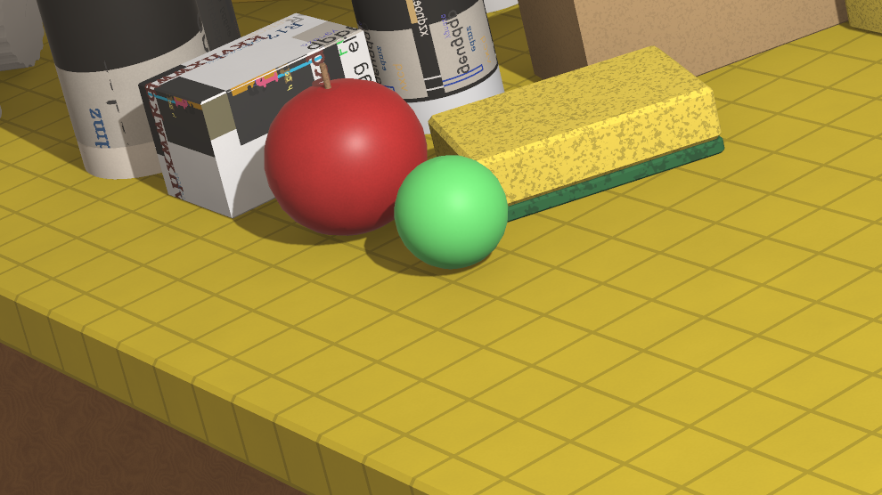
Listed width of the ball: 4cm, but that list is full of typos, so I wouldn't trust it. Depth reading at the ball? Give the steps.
Actual size ~ 4.2 cm
Edges: (395, 211), (507, 211)
Size in the image = 507 - 395 = 112 px
Focal length ~ 2900 px
Distance = focal length * actual size / size in the image = 2900 * 4.2 / 112 = 108.8 cm
